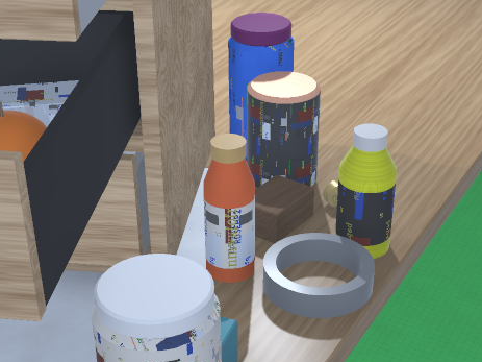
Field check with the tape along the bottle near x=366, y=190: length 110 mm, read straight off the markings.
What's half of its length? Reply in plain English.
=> Going by the figure you gave, it's 55 mm.
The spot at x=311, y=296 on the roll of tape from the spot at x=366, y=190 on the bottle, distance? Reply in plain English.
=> It comes to 115 mm.
